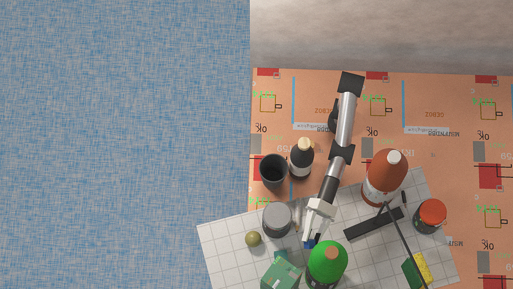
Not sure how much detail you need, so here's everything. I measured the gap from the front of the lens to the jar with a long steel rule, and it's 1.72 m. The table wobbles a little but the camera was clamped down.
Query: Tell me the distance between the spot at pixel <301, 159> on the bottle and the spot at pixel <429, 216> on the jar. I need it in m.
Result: It comes to 0.25 m.
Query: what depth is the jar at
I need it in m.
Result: 1.72 m, going by the figure you gave.
